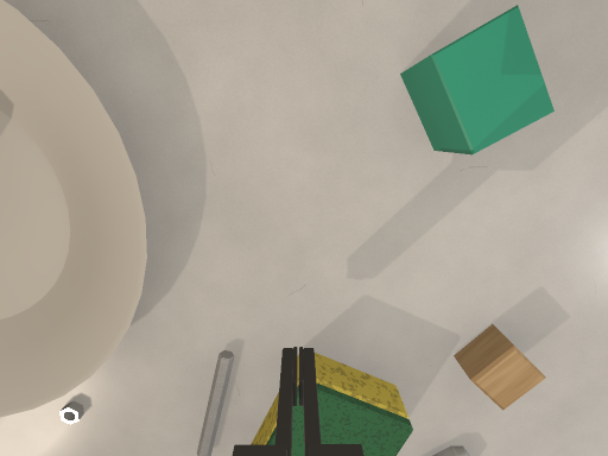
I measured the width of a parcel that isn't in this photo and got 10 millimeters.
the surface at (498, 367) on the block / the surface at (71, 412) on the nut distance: 225 millimeters.
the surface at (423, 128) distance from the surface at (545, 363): 145 millimeters.
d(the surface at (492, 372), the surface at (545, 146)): 107 millimeters.
